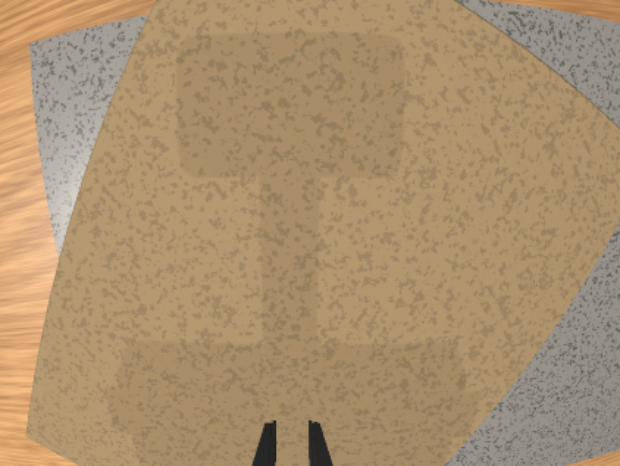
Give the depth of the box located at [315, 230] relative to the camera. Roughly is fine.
Approx. 12 centimetres
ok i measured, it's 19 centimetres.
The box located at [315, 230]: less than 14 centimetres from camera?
No
